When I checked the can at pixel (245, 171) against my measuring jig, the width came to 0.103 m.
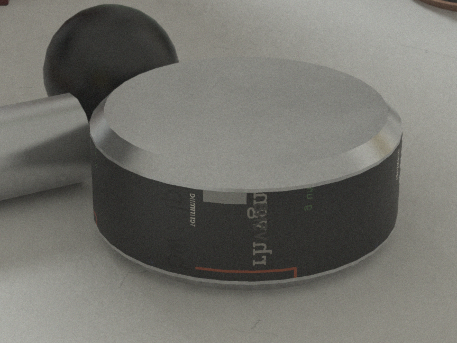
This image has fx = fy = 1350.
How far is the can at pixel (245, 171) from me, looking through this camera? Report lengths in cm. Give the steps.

Physical size = 10.3 cm (your figure)
Opposite edges: (91, 173), (400, 173)
Apparent size = 400 - 91 = 309 px
Distance = focal length * physical size / apparent size = 1350 * 10.3 / 309 = 45.0 cm
